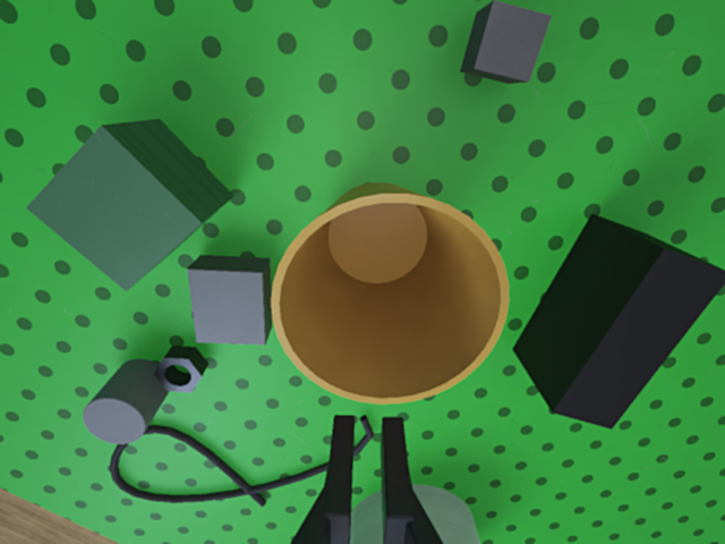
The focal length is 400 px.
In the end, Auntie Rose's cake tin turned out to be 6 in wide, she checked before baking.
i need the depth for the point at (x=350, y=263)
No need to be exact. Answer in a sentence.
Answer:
The camera sees the point at (x=350, y=263) at a depth of 9 in.
